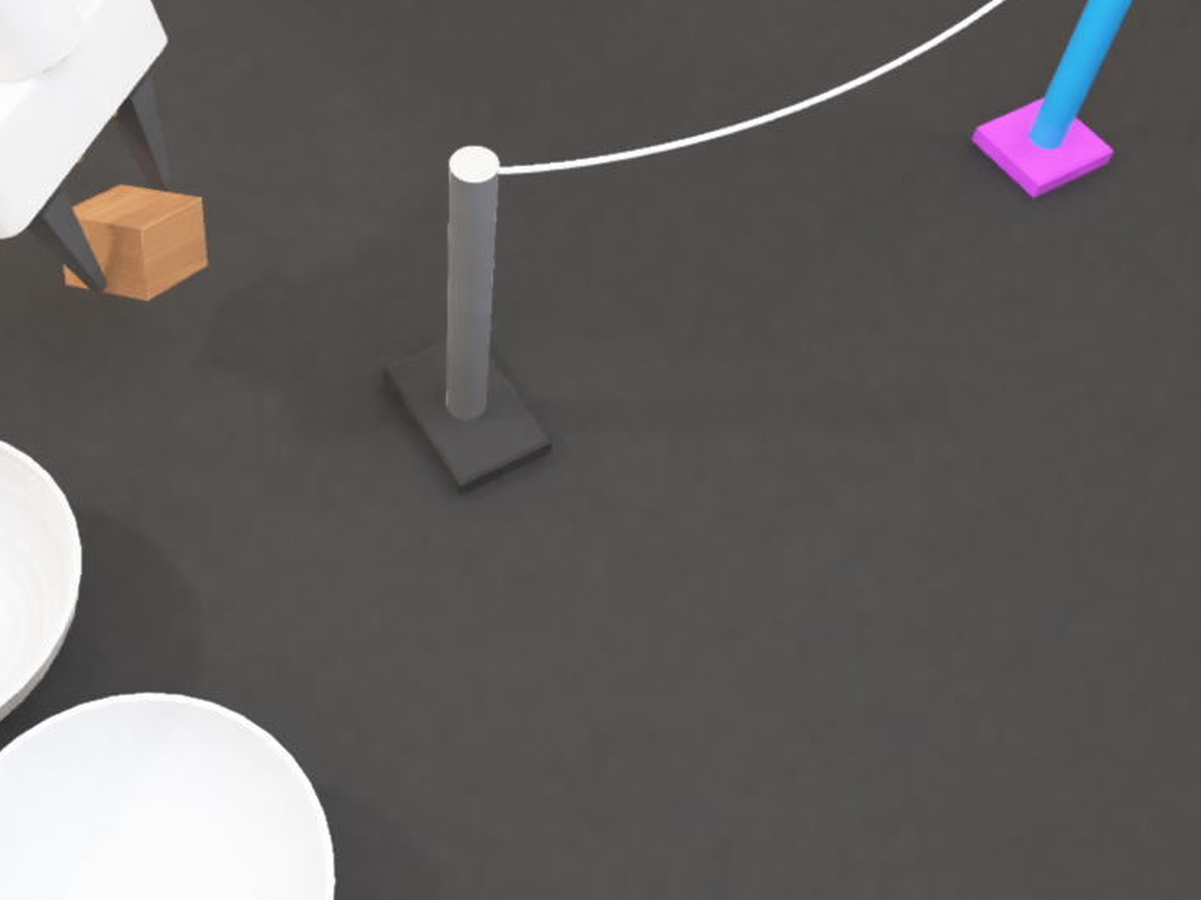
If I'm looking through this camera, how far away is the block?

783 mm

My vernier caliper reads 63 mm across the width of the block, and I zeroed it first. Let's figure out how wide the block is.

63 mm

